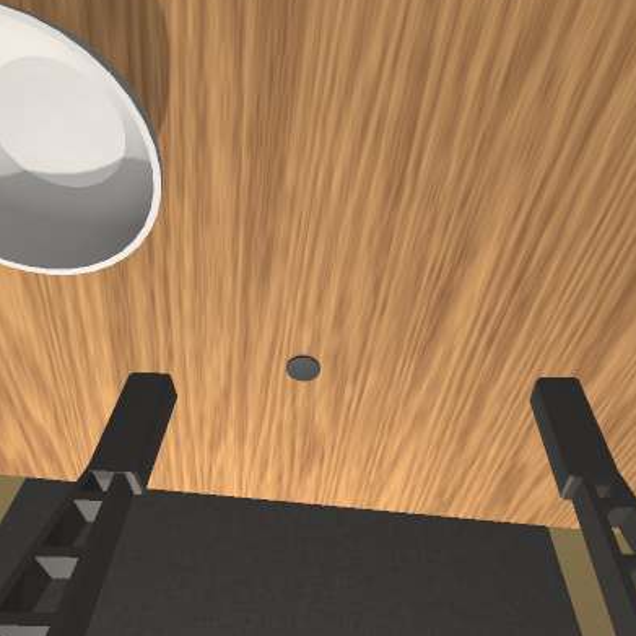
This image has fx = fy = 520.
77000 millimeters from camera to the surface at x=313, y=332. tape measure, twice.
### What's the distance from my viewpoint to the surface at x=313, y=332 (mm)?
I think there's been a mix-up: it looks like 312 millimeters, not 77000 millimeters.

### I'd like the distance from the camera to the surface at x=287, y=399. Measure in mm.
352 millimeters

